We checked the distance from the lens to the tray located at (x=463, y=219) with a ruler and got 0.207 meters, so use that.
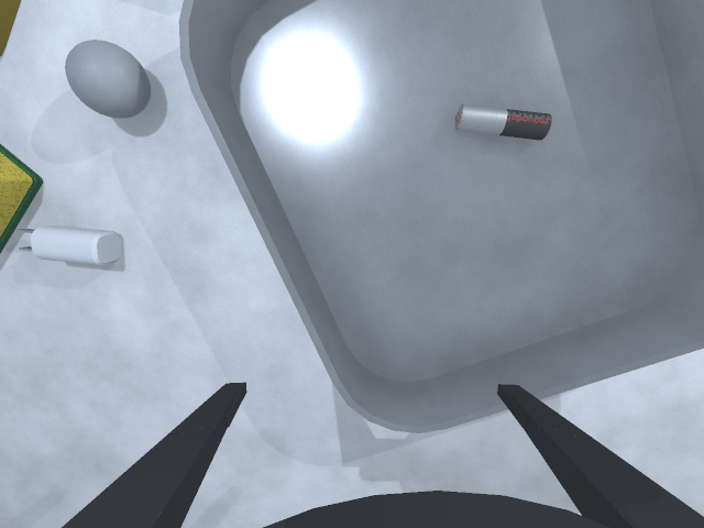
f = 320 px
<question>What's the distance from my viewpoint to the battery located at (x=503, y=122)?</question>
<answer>About 0.181 meters</answer>
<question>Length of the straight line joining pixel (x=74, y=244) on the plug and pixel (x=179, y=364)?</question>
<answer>About 0.109 meters</answer>
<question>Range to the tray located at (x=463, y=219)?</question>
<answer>0.207 meters</answer>
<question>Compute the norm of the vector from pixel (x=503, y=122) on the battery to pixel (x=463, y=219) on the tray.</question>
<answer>About 0.059 meters</answer>
